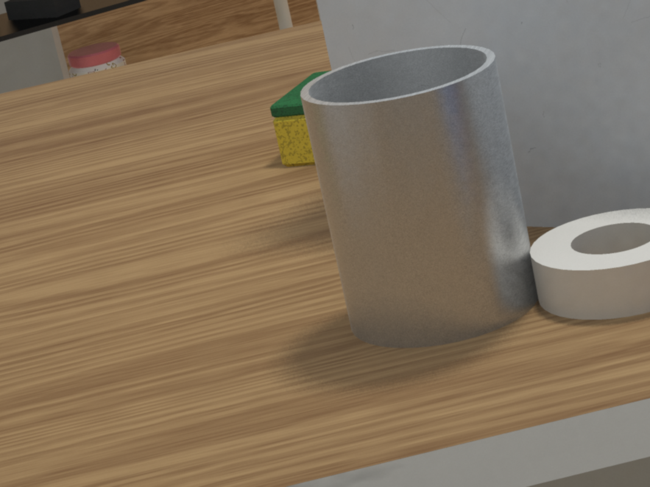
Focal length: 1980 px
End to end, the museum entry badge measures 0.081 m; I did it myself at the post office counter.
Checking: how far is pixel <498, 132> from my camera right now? 0.705 m.
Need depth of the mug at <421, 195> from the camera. 0.693 m.
